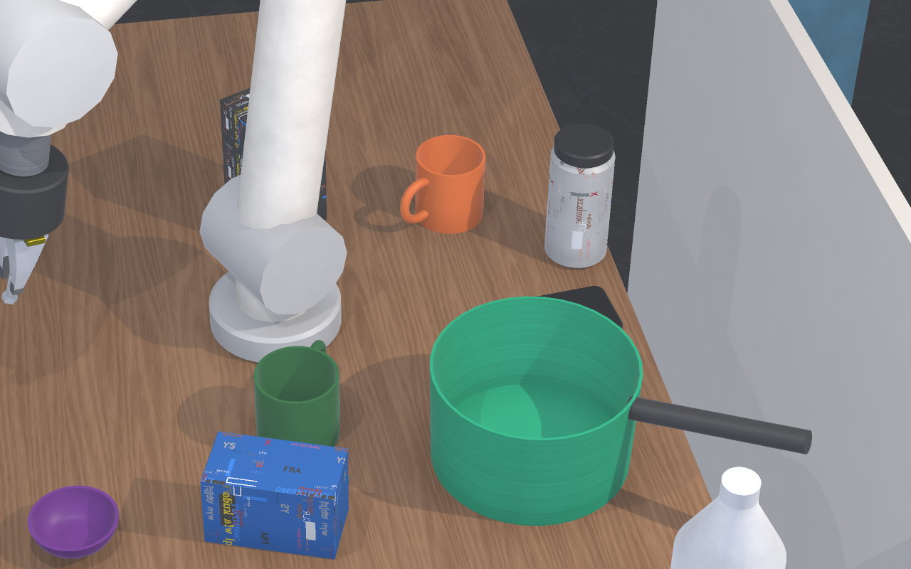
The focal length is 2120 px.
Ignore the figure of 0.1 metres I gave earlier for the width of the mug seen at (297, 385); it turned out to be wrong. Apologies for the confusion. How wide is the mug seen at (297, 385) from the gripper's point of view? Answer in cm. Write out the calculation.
Distance from the camera ≈ 201.3 cm
Opposite edges: (255, 394), (339, 393)
Size in pixels = √((339 − 255)² + (394 − 393)²) = 84 px
Physical size = distance from the camera × size in pixels ÷ focal length = 201.3 × 84 ÷ 2120 = 8.0 cm
